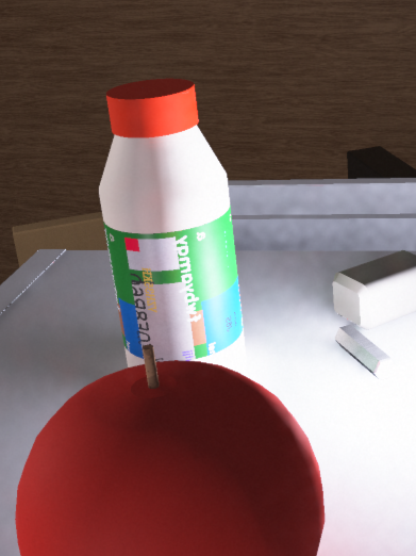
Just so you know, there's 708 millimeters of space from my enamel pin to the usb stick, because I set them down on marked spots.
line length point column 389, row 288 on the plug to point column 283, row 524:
184 millimeters.
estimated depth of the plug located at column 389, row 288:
374 millimeters.
